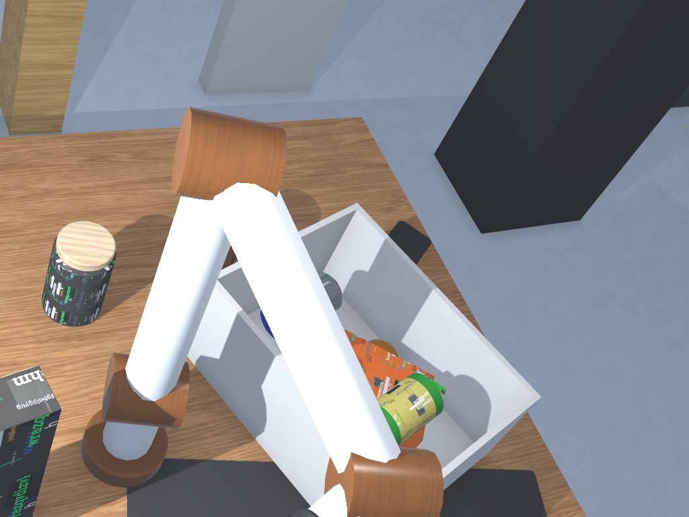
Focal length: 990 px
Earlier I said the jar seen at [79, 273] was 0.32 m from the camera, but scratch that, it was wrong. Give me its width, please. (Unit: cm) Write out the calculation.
Depth ≈ 134.0 cm
Edges: (48, 266), (108, 281)
Size in pixels = √((108 - 48)² + (281 - 266)²) = 62 px
Actual size = depth × size in pixels / focal length = 134.0 × 62 / 990 = 8.4 cm
